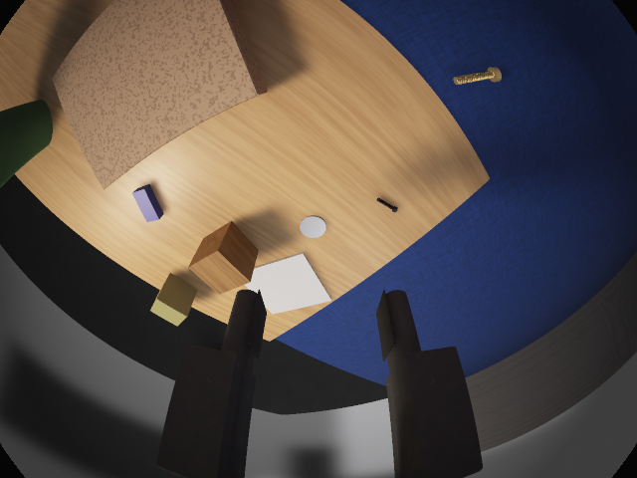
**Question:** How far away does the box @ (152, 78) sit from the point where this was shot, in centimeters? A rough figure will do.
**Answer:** 9

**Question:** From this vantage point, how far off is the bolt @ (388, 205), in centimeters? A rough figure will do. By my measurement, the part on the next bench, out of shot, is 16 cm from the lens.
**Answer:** 18

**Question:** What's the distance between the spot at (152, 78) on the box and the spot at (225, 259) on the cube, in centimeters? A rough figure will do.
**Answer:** 13

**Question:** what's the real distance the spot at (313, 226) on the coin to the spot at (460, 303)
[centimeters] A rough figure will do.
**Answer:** 24

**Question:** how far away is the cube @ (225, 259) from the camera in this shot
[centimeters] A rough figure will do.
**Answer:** 16

